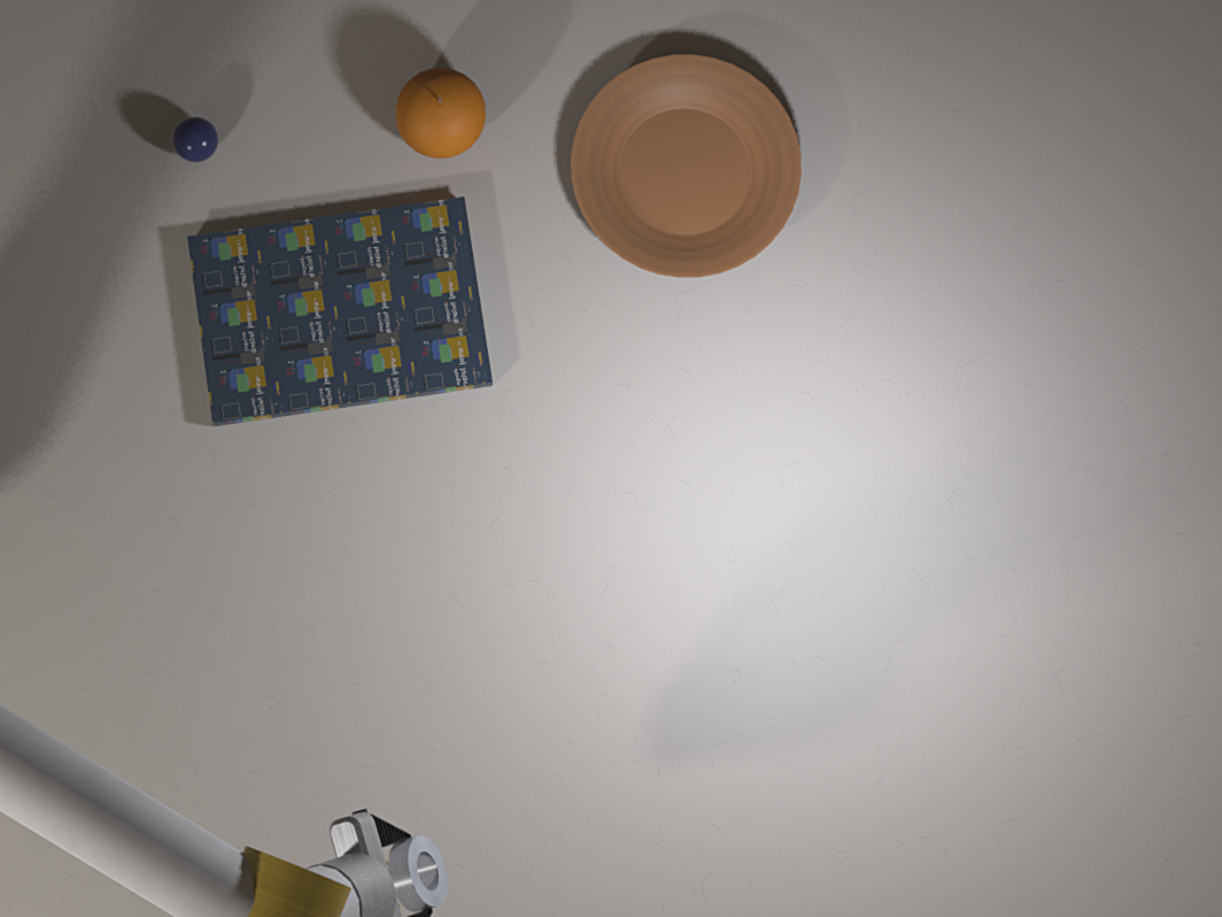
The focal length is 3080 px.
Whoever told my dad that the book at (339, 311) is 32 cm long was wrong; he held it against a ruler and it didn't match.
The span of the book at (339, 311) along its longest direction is 24 cm.
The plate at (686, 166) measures 20 cm across.
